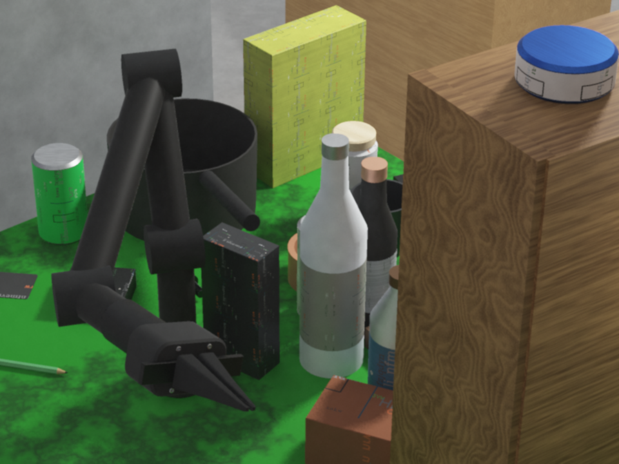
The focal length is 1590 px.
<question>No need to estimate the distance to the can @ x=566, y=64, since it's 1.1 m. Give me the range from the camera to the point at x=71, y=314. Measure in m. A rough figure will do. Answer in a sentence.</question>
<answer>The camera is separated from the point at x=71, y=314 by 1.3 m.</answer>
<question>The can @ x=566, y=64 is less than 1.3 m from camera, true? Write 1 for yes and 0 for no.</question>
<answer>1</answer>
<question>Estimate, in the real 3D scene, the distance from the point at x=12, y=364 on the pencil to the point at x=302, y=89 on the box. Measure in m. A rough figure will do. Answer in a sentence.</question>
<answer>The straight-line distance between the point at x=12, y=364 on the pencil and the point at x=302, y=89 on the box is 0.5 m.</answer>
